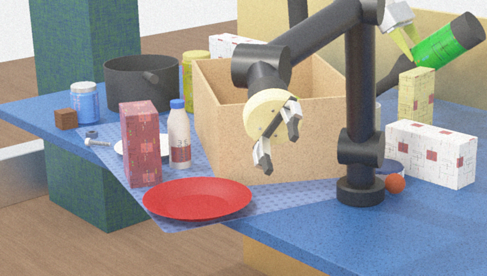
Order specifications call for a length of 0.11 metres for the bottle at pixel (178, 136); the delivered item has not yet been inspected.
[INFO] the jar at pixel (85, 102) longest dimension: 0.11 metres.
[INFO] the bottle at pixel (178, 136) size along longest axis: 0.15 metres.
